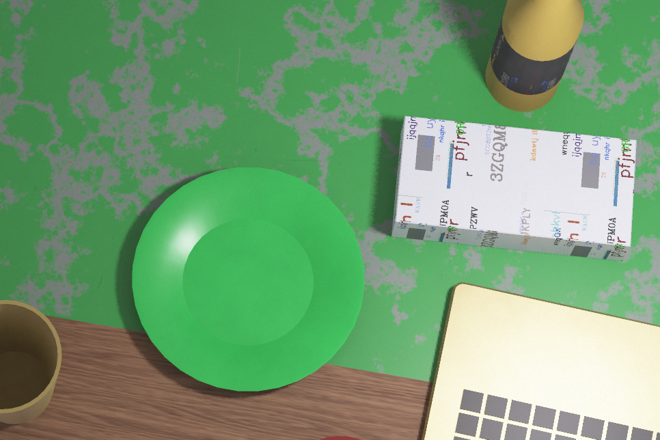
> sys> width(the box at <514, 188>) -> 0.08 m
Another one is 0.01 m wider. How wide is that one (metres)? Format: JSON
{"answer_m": 0.09}
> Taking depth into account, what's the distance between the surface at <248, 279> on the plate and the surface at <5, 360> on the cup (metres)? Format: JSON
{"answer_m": 0.17}
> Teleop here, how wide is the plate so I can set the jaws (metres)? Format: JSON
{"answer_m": 0.15}
